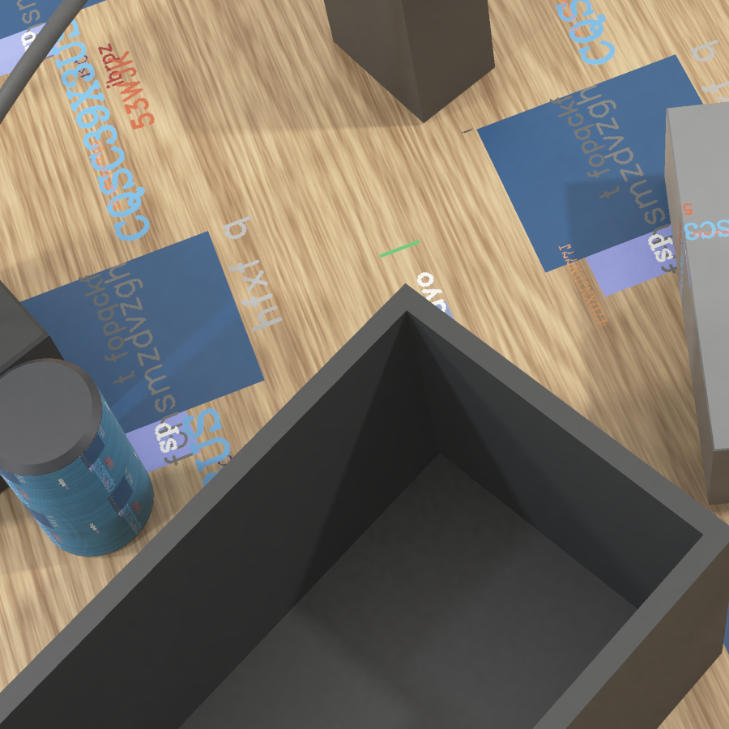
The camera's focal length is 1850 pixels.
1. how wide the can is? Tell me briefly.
About 0.064 metres across.
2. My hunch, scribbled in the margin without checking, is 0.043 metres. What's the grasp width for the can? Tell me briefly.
It measures about 0.064 metres.
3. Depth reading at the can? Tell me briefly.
Roughly 0.926 metres.
